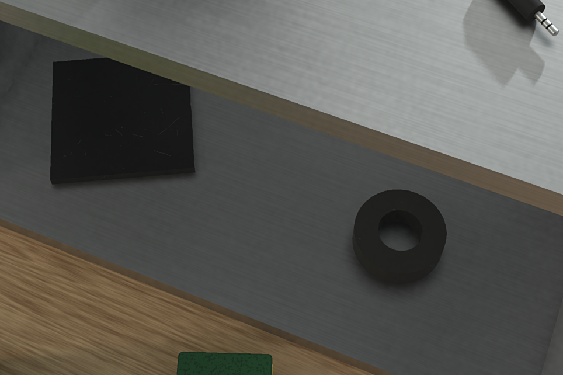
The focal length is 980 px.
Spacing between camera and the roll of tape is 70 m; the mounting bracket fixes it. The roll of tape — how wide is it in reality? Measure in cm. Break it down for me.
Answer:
70 m can't be right, so I'll go by the picture.
Depth ≈ 70.1 cm
Opposite edges: (354, 221), (442, 251)
Span in pixels = √((442 - 354)² + (251 - 221)²) = 93 px
Physical span = depth × span in pixels / focal length = 70.1 × 93 / 980 = 6.7 cm
